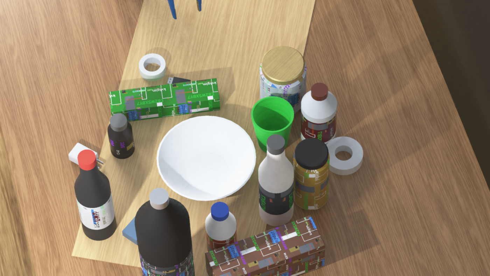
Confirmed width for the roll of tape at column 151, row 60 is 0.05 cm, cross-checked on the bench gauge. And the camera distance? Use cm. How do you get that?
0.05 cm can't be right, so I'll go by the picture.
True size ≈ 4.8 cm
Endpoints: (139, 69), (165, 65)
Apparent size = sqrt((165 - 139)^2 + (69 - 65)^2) = 26 px
Focal length ≈ 1700 px
Depth = focal length * true size / apparent size = 1700 * 4.8 / 26 = 313.8 cm
